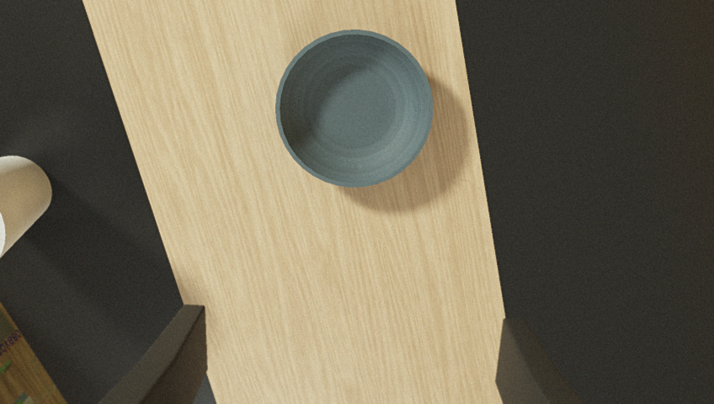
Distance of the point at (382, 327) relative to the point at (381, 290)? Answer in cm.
3.2 cm

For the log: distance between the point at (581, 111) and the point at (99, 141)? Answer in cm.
34.1 cm

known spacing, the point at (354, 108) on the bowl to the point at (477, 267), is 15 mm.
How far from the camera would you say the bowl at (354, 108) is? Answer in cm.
41.8 cm

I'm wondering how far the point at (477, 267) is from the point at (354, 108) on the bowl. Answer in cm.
15 mm can't be right. It looks like about 15.4 cm.

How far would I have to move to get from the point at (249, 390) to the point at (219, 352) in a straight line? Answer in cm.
4.2 cm

